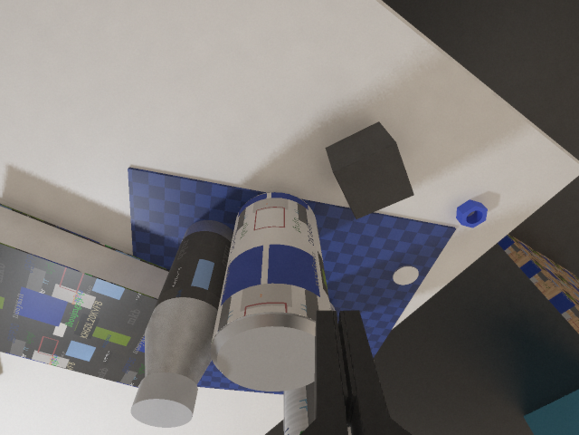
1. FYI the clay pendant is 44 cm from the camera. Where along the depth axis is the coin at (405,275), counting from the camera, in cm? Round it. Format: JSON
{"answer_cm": 30}
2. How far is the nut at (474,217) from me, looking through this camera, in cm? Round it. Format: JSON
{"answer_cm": 26}
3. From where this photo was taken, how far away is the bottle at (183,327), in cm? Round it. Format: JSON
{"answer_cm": 18}
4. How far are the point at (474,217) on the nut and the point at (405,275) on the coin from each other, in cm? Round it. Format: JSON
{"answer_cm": 8}
